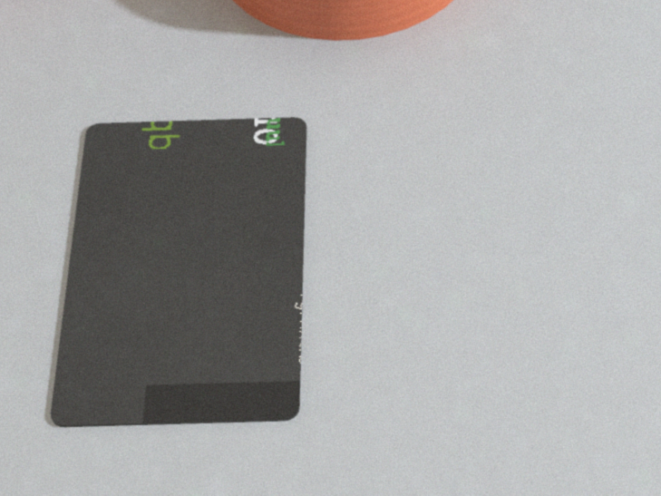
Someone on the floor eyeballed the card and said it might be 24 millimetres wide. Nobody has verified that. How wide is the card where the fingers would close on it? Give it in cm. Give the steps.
Depth ≈ 42.4 cm
Edges: (69, 269), (302, 275)
Size in the image = √((302 − 69)² + (275 − 269)²) = 233 px
Focal length ≈ 1850 px
Real size = depth × size in the image ÷ focal length = 42.4 × 233 ÷ 1850 = 5.3 cm
